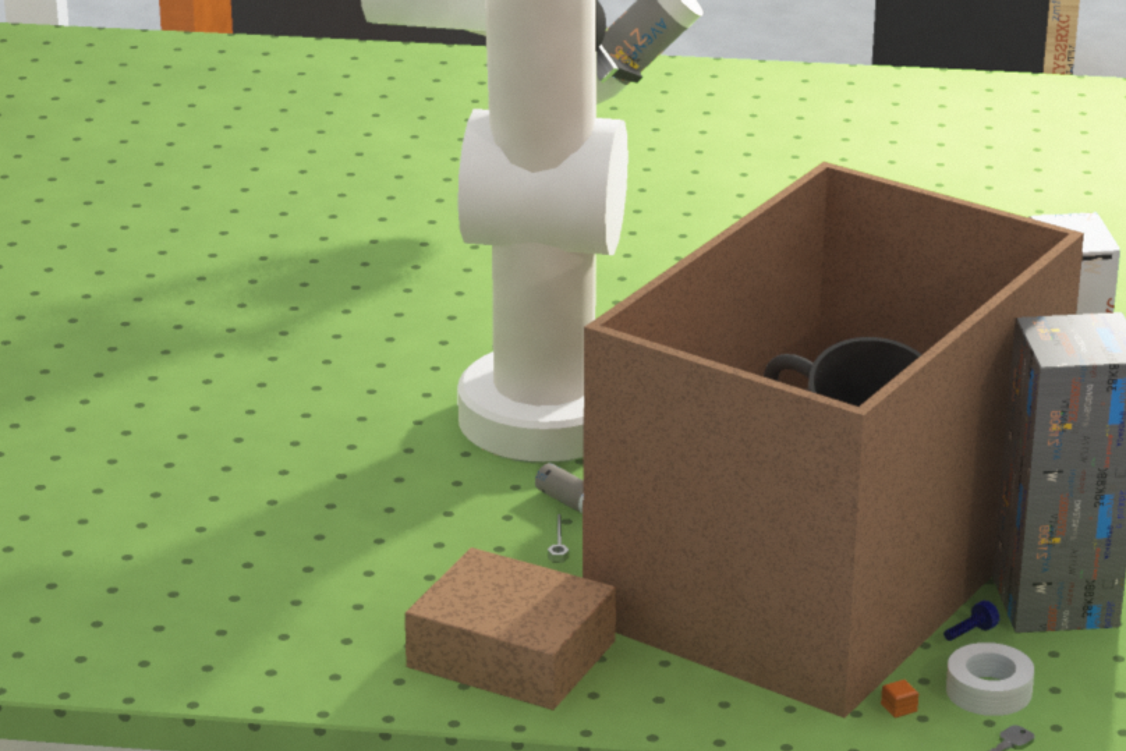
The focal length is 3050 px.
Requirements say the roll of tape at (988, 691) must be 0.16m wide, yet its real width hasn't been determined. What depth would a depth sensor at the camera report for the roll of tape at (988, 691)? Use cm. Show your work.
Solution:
True span ≈ 5.3 cm
Edges: (948, 675), (1031, 683)
Apparent span = √((1031 - 948)² + (683 - 675)²) = 83 px
Depth = focal length × true span / apparent span = 3050 × 5.3 / 83 = 194.8 cm
